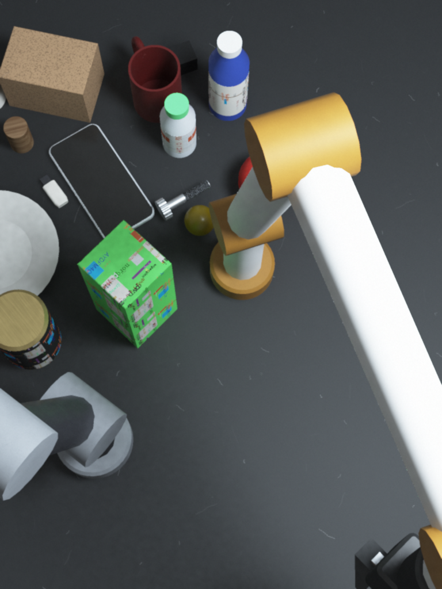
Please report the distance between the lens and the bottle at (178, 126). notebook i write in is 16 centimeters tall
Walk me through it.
True size ≈ 4.4 cm
Edge pixels: (161, 126), (195, 124)
Apparent size = √((195 - 161)² + (126 - 124)²) = 34 px
Focal length ≈ 990 px
Depth = focal length · true size / apparent size = 990 · 4.4 / 34 = 128.1 cm
